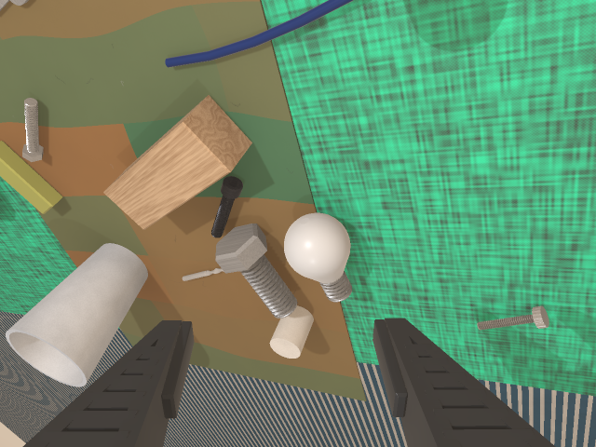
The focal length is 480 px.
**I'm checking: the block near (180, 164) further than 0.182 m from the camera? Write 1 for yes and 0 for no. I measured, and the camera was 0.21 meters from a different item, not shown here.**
1

